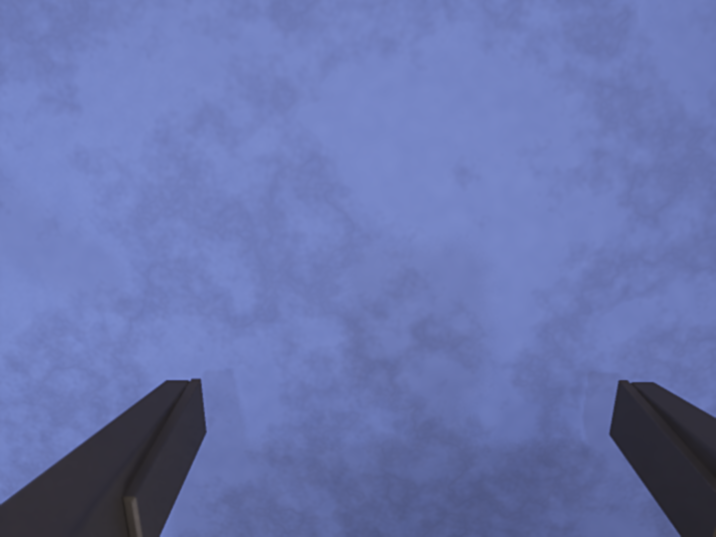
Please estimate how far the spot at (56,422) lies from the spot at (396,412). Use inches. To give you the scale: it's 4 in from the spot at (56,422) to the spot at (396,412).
4 in
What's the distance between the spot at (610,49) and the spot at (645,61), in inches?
approx. 0.4 in
